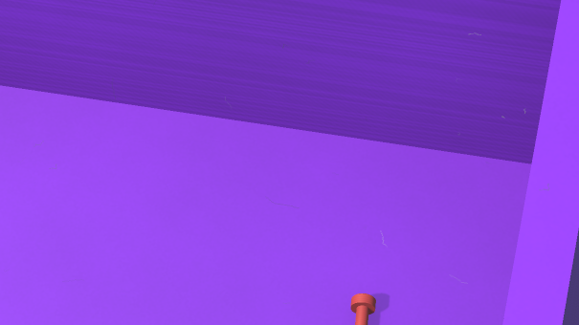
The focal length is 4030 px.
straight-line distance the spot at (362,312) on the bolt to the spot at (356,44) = 2.4 in
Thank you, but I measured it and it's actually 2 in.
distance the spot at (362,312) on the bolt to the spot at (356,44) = 2 in
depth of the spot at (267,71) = 30.6 in
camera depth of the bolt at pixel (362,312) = 30.1 in
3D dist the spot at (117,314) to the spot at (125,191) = 1.1 in
